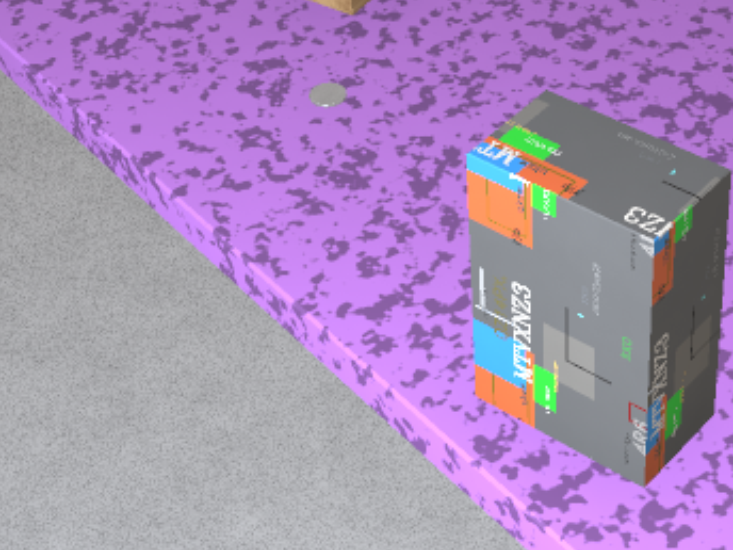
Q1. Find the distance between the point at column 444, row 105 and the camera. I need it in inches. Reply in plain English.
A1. The depth of the point at column 444, row 105 is 47 inches.

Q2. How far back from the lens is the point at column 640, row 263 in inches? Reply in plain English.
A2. The distance between the lens and the point at column 640, row 263 is 34 inches.

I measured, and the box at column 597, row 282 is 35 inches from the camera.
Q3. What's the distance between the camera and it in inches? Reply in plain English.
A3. Along the camera's viewing axis, the box at column 597, row 282 is 35 inches out.

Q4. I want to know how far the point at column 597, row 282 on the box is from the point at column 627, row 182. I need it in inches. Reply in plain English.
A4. The 3D distance between the point at column 597, row 282 on the box and the point at column 627, row 182 comes to 2 inches.

